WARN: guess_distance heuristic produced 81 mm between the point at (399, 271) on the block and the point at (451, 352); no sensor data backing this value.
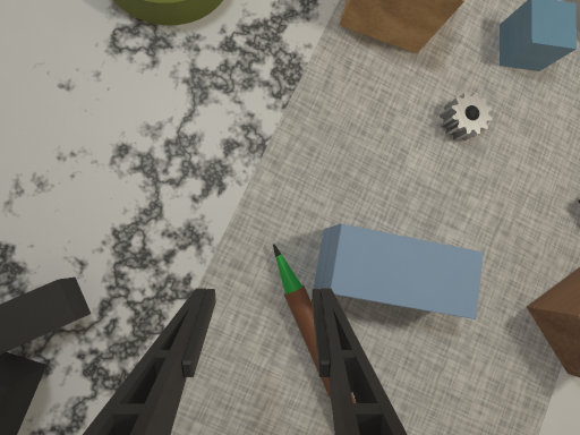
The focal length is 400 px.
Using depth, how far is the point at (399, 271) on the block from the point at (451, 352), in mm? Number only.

92

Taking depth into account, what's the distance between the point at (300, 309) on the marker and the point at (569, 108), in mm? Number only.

256

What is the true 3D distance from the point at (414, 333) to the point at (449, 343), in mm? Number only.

26

